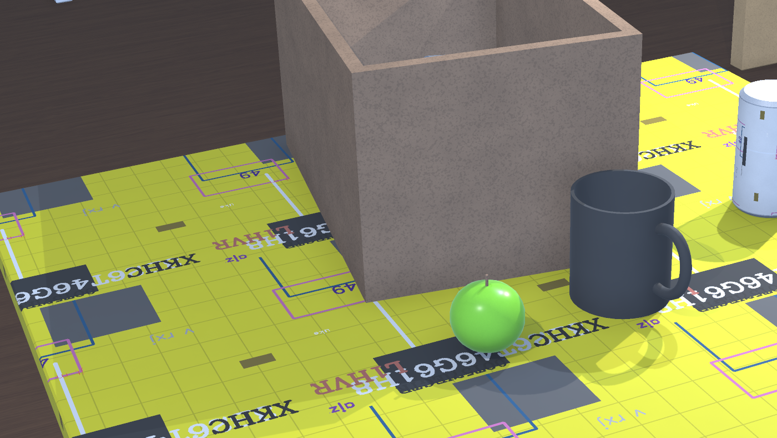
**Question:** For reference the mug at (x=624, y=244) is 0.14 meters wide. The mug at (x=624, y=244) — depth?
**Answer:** About 1.61 meters.

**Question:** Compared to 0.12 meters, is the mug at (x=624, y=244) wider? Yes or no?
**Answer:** Yes.

